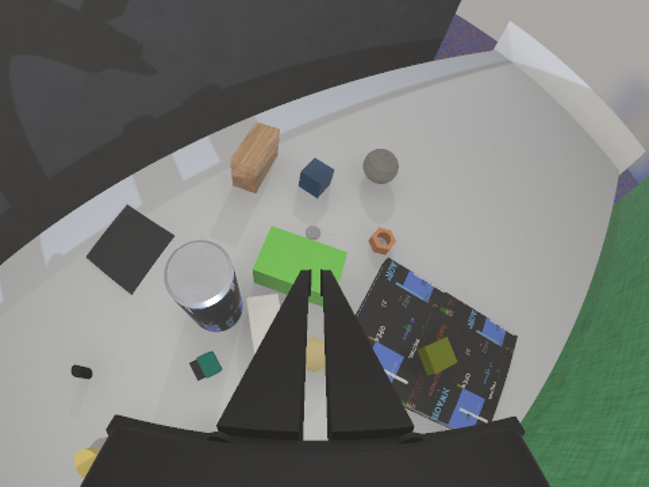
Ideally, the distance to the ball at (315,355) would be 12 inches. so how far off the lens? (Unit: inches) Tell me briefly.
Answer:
Around 12.9 inches.
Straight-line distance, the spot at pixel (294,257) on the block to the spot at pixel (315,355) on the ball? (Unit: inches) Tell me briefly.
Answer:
roughly 4.5 inches
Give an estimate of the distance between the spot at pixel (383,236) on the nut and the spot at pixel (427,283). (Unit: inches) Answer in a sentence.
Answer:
That's roughly 3.7 inches.
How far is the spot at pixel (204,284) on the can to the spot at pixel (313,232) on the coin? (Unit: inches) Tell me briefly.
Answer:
8.1 inches
